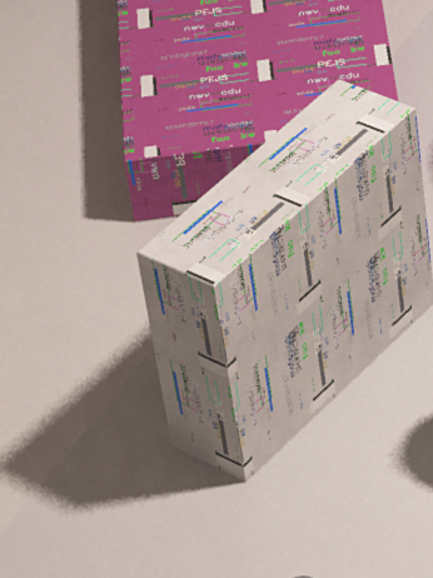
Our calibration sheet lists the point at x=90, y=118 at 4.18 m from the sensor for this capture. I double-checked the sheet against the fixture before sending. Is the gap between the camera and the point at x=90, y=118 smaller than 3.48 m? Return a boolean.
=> False
